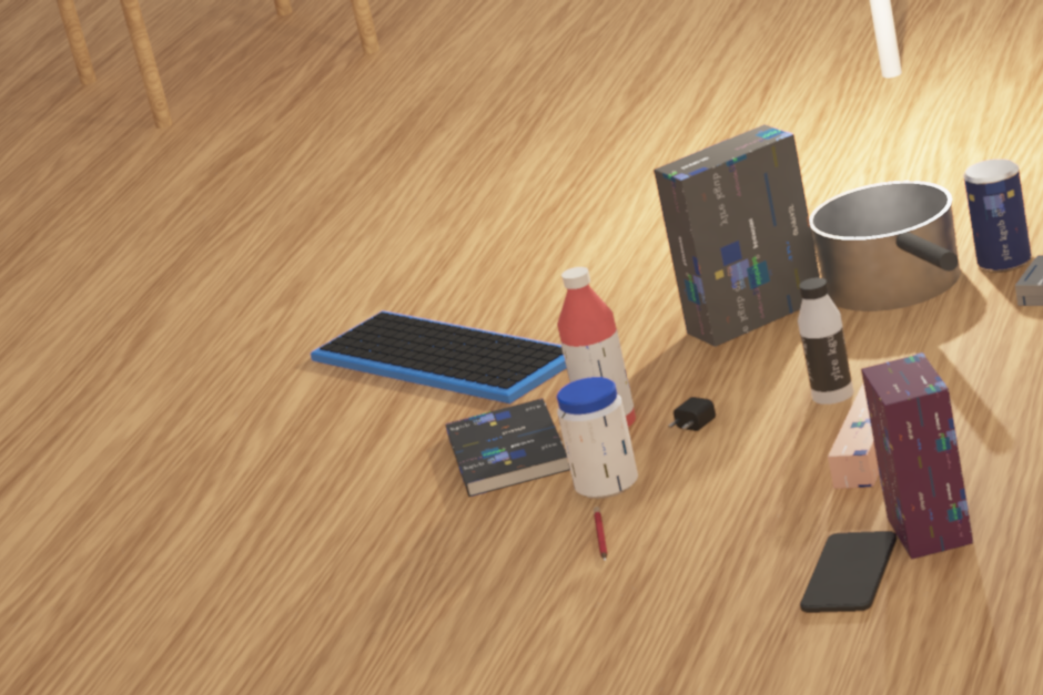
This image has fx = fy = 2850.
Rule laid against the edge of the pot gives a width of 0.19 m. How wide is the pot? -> 0.19 m
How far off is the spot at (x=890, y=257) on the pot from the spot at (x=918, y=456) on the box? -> 0.71 m
